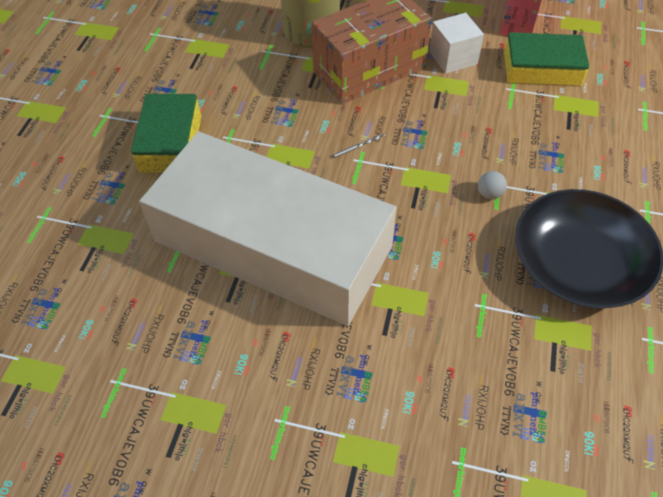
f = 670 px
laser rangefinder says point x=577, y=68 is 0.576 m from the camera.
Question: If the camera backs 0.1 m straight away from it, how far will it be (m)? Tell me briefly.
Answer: That comes to 0.676 m.

